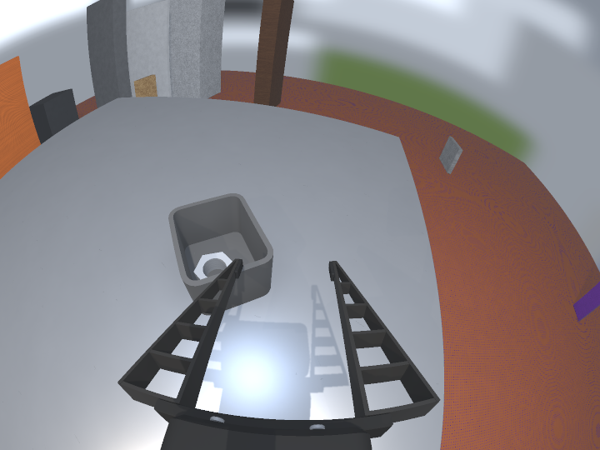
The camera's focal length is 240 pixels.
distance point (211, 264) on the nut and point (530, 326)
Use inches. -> Estimated: 67.3 inches.
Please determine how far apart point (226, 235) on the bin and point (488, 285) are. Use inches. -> About 57.6 inches apart.
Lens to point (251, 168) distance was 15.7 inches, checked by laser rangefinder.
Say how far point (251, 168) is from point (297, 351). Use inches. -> Straight line: 12 inches.
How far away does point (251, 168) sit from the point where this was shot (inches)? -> Depth: 15.7 inches.
